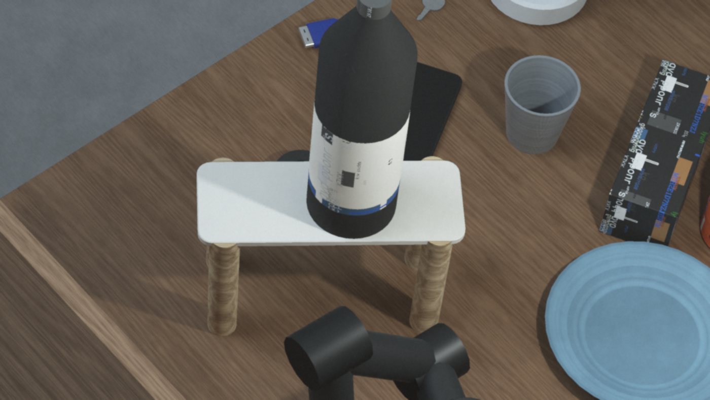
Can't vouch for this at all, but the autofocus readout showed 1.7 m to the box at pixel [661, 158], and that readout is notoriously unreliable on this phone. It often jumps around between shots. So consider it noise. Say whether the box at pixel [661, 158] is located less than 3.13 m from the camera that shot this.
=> Yes
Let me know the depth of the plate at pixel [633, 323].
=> Looks like 2.28 m.
